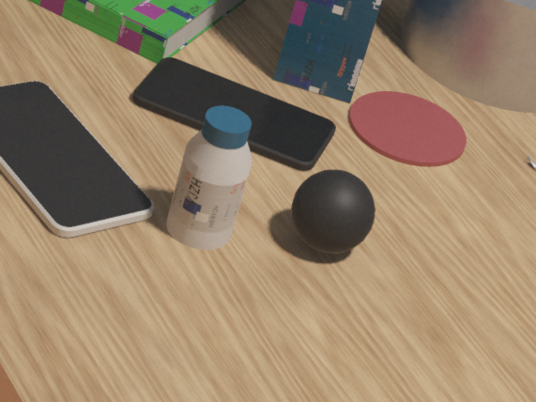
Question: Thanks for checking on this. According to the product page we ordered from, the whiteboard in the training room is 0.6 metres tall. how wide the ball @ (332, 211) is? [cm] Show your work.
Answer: Depth ≈ 123.5 cm
Edge pixels: (291, 211), (375, 211)
Apparent size = 375 - 291 = 84 px
Focal length ≈ 1850 px
Actual size = depth · apparent size / focal length = 123.5 · 84 / 1850 = 5.6 cm
